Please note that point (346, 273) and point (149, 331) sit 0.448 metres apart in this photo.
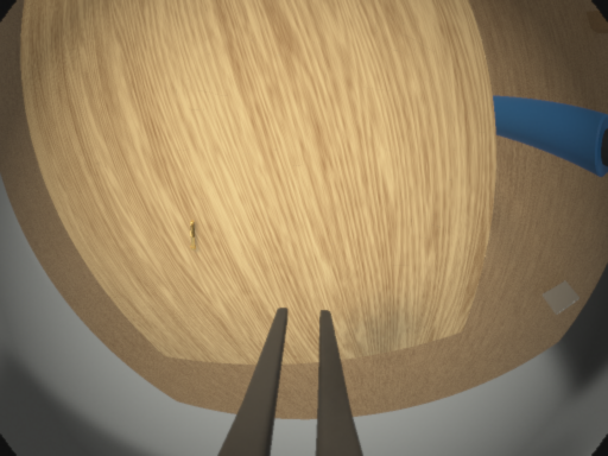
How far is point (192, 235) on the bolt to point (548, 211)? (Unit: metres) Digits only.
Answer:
2.489
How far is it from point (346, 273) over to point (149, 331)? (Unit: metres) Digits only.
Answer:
0.448
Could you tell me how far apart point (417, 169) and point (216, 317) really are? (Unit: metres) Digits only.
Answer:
0.338
